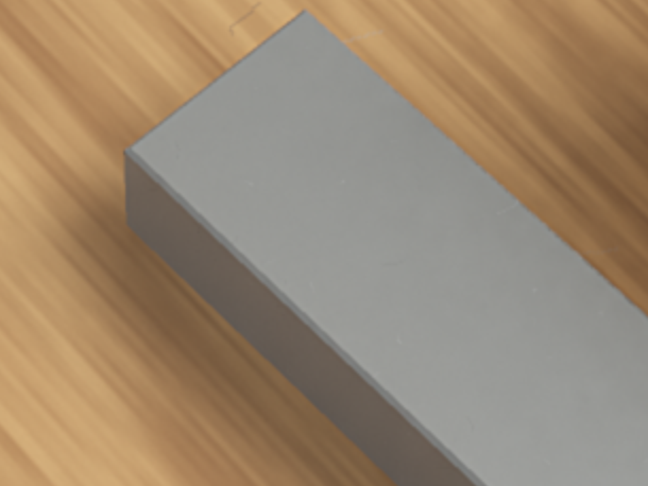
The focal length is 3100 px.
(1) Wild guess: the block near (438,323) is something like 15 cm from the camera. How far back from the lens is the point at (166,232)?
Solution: roughly 70.8 cm
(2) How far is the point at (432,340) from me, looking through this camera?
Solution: roughly 67.4 cm
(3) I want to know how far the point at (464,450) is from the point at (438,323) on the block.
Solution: roughly 3.1 cm
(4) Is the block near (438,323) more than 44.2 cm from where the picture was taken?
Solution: yep
